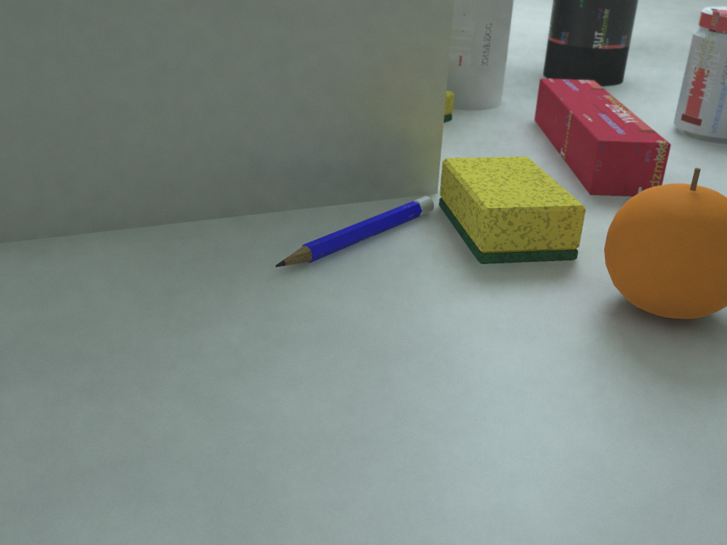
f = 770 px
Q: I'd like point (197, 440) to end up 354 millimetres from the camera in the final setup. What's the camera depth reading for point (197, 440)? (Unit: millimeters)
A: 280 millimetres.
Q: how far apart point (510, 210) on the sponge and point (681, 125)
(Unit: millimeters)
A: 335 millimetres.
